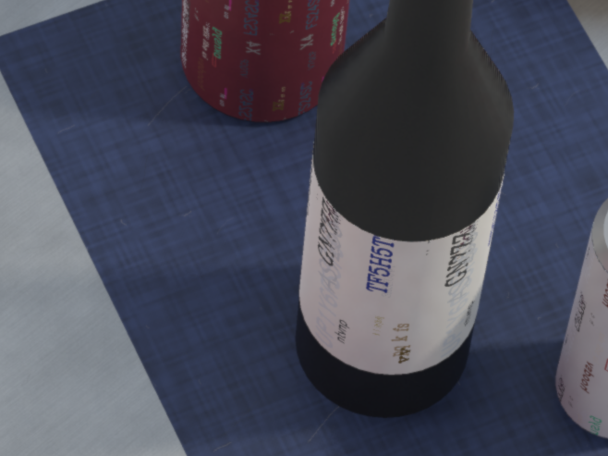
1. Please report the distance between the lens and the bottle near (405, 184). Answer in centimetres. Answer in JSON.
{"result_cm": 123}
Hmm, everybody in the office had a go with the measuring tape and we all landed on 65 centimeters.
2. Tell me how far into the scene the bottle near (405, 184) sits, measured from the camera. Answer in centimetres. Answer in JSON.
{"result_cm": 65}
